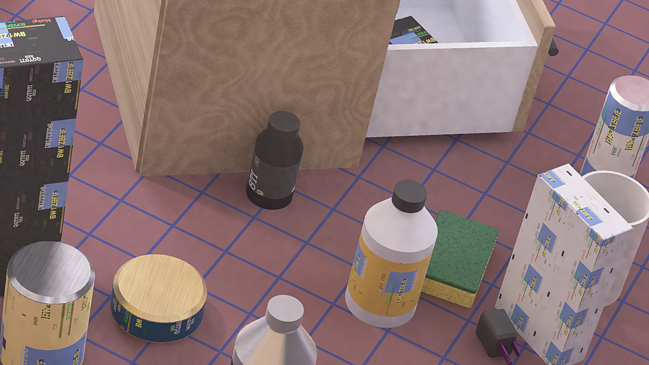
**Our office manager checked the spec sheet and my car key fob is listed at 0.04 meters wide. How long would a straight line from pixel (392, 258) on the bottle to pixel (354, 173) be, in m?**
0.23 meters.

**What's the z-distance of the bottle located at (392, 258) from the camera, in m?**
1.89 meters.

